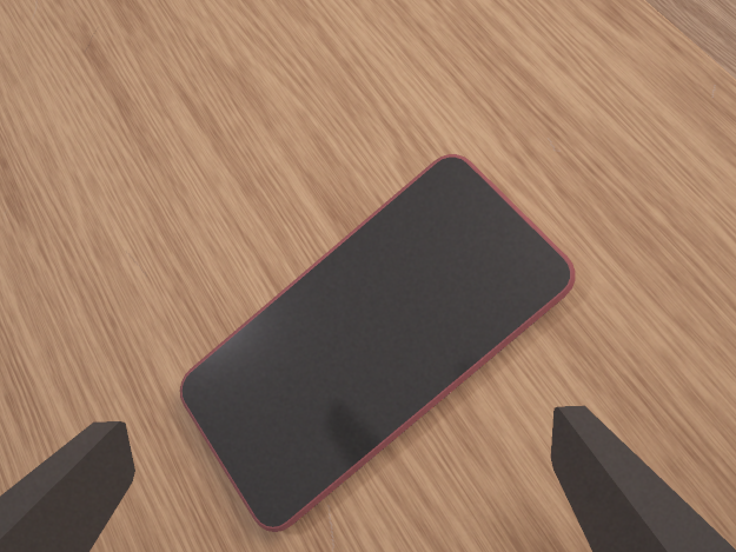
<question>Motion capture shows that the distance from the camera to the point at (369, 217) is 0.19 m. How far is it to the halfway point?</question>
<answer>0.095 m.</answer>
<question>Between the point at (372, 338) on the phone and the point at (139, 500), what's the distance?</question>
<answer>About 0.112 m.</answer>
